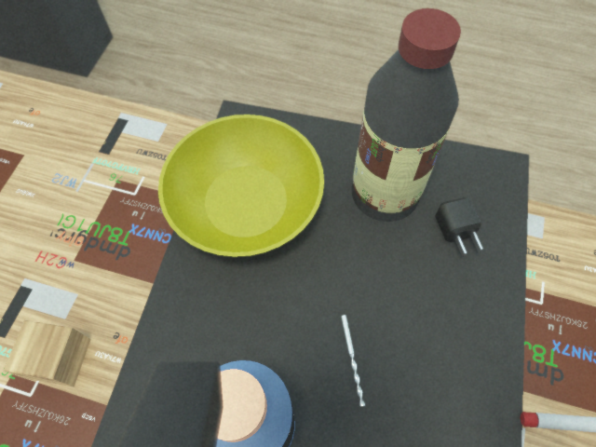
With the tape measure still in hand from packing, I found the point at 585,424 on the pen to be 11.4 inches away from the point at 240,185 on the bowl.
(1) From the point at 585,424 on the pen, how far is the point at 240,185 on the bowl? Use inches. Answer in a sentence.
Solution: The stated value is 11.4 inches.
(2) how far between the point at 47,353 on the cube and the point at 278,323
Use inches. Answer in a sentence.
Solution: It comes to 5.8 inches.
